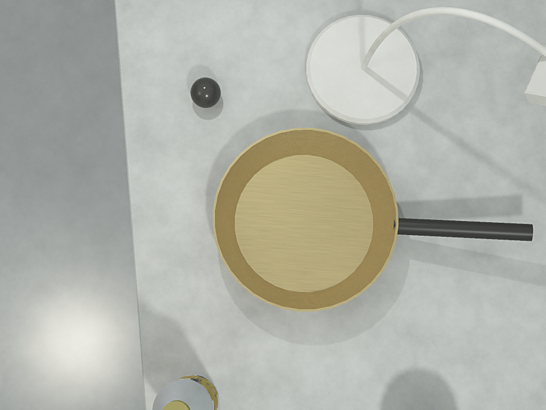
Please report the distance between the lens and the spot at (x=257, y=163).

approx. 103.6 centimeters

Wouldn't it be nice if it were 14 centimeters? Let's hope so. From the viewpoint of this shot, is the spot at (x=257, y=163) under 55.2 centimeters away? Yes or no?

no

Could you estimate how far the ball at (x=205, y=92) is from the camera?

approx. 102.7 centimeters

